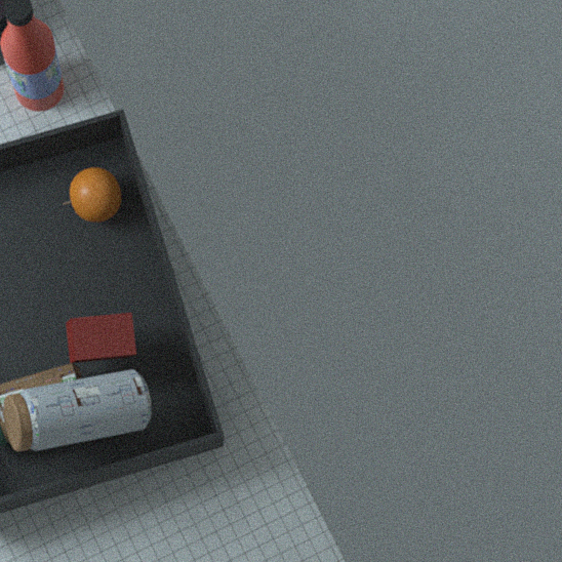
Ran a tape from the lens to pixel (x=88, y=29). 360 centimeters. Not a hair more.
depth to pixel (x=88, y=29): 360 centimeters
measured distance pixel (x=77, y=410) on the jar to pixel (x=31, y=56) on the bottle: 52 centimeters
